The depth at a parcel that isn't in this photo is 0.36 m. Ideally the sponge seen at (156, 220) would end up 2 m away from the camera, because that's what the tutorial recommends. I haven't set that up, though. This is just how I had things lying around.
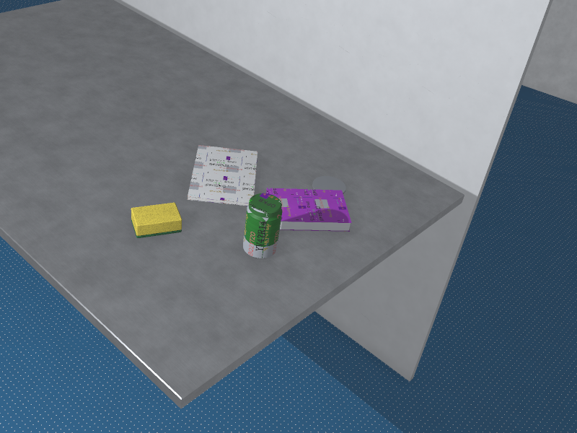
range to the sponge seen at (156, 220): 1.47 m
